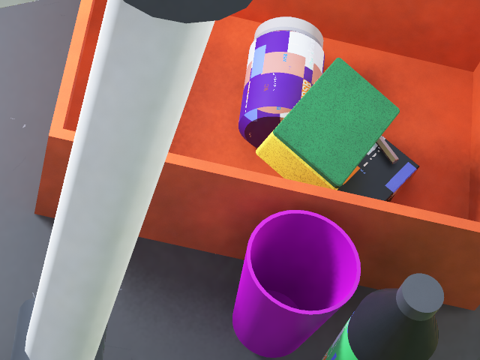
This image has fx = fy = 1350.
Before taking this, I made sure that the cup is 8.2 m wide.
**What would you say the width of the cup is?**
About 8.2 cm, going by the photo. Is 8.2 m a typo?

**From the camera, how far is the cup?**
109.1 cm.

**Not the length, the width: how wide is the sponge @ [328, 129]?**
6.8 cm.

